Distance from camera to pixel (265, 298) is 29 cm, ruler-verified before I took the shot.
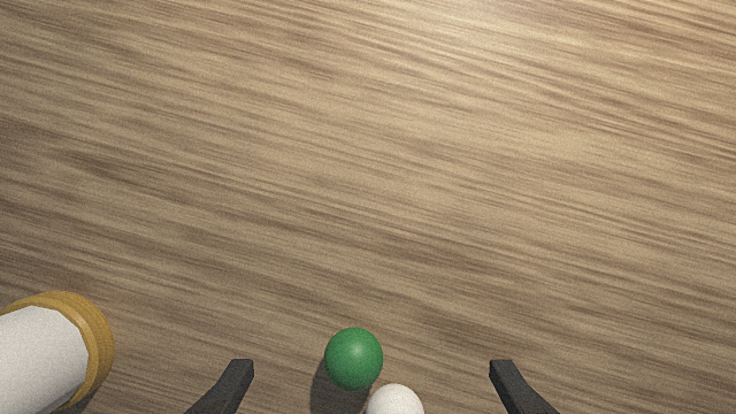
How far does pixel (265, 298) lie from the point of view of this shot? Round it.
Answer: 29 cm
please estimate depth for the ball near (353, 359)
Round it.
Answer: 25 cm
